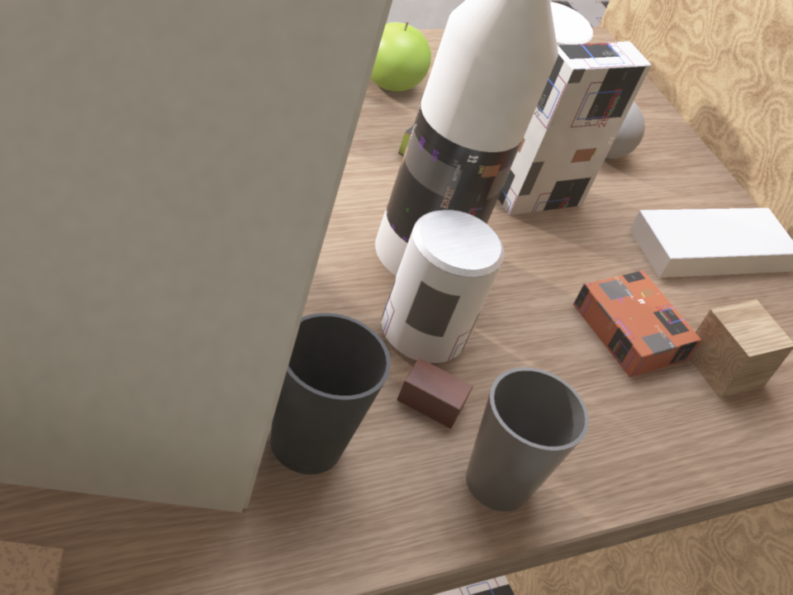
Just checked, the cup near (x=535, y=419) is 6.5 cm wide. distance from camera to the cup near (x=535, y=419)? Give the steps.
Real size ≈ 6.5 cm (your figure)
Edges: (479, 426), (567, 456)
Size in the image = √((567 − 479)² + (456 − 426)²) = 93 px
Focal length ≈ 1090 px
Distance = focal length × real size / size in the image = 1090 × 6.5 / 93 = 76.2 cm
